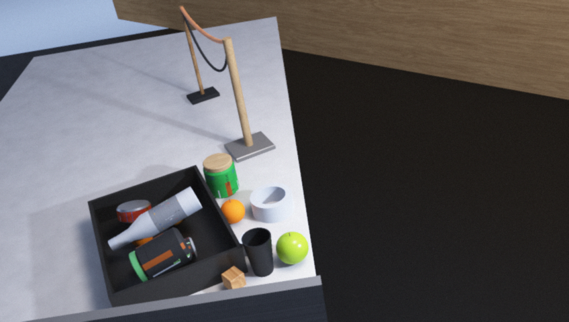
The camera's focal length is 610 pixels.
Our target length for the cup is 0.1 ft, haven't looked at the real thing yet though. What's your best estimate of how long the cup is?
0.4 ft
